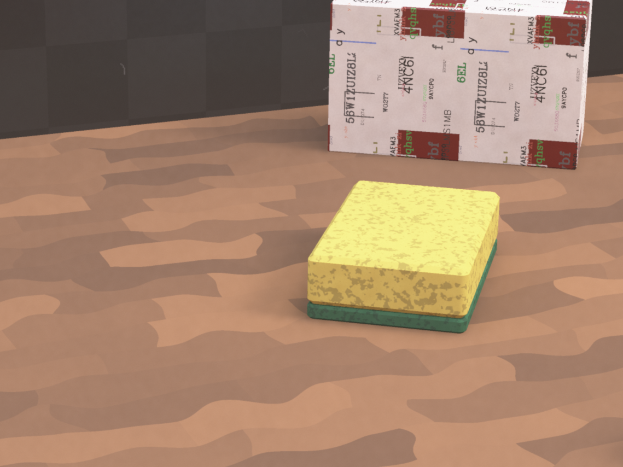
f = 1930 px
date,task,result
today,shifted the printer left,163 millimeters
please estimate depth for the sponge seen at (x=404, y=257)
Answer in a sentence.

The sponge seen at (x=404, y=257) sits about 742 millimeters away.

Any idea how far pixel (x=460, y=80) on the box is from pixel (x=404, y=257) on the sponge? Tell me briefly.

Approximately 204 millimeters.

